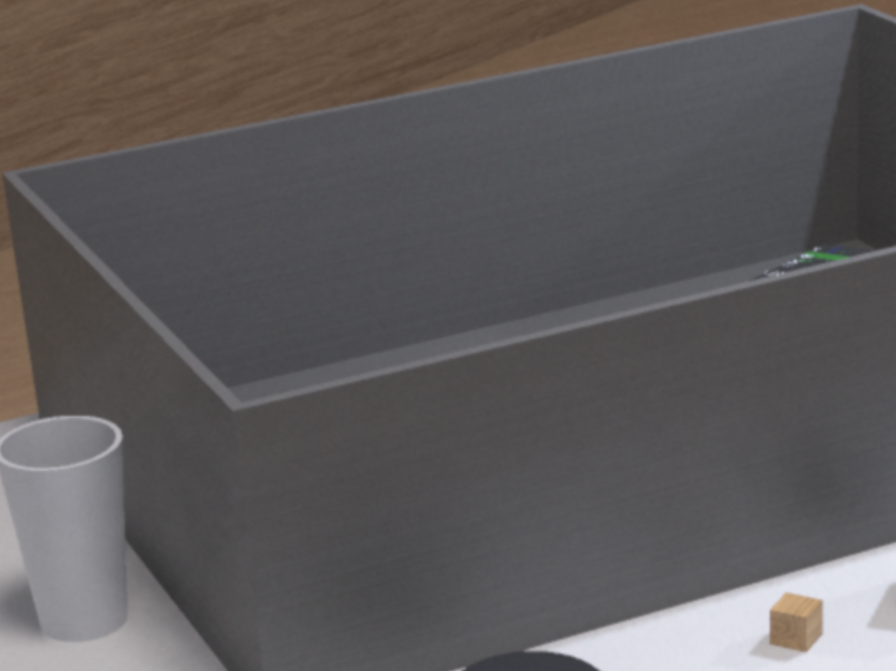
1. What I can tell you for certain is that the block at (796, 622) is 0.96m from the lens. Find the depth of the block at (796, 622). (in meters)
0.96m
